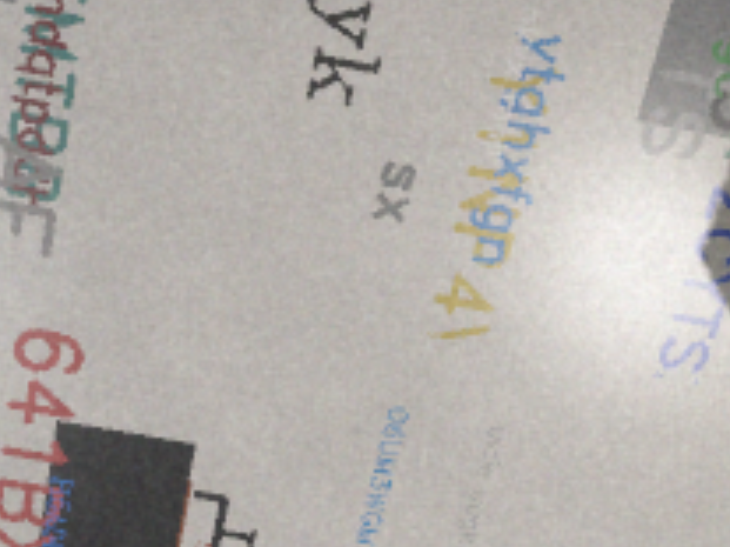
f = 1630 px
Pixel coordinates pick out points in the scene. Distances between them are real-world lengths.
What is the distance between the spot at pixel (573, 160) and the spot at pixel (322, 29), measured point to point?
5.3 centimeters or so.

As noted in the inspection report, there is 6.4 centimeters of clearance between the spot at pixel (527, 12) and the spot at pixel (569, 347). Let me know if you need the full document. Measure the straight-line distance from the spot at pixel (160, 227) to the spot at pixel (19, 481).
It comes to 6 centimeters.

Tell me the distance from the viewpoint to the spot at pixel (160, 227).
The depth is 29.7 centimeters.

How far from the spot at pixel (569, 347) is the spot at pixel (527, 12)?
6.4 centimeters

